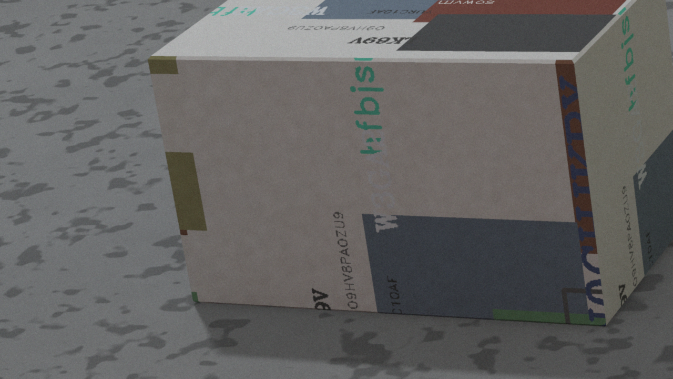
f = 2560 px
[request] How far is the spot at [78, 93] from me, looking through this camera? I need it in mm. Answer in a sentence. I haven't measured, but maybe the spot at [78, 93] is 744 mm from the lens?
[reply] It's roughly 931 mm from the lens.
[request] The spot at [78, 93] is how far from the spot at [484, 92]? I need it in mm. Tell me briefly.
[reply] 294 mm
